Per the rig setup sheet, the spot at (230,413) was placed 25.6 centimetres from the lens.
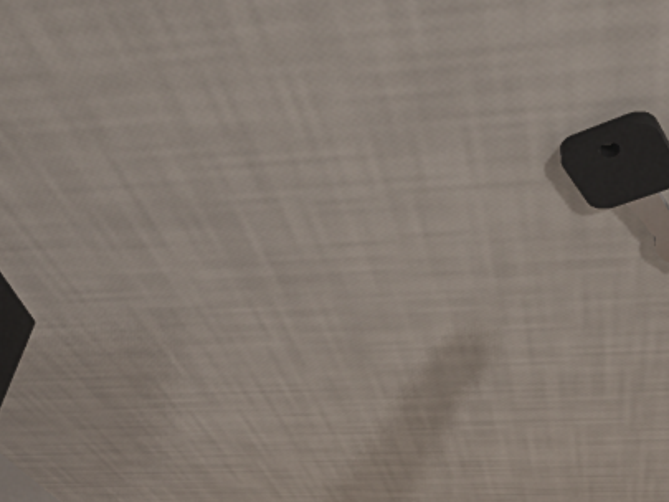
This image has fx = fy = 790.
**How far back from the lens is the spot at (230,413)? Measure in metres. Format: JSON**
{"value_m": 0.256}

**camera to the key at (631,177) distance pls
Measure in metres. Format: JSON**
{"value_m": 0.148}

